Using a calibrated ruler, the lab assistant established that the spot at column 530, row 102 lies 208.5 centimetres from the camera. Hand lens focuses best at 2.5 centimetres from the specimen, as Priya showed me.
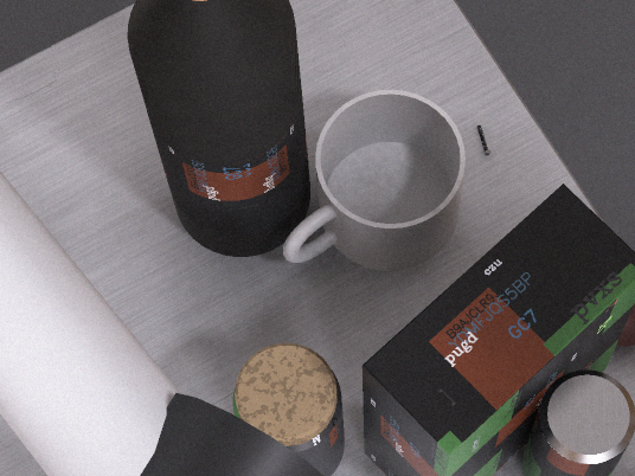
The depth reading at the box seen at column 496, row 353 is 92.8 centimetres.
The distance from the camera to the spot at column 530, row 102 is 208.5 centimetres.
